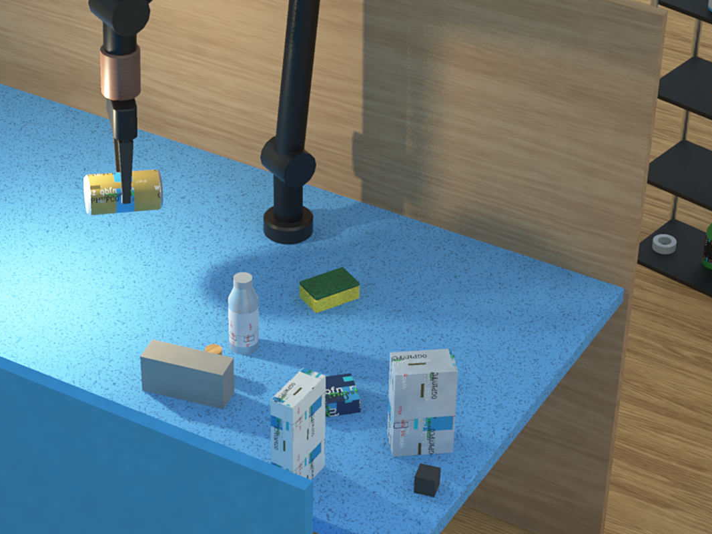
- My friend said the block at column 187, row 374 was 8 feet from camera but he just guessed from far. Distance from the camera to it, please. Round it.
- 10 feet
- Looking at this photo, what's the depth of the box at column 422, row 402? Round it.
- 10 feet
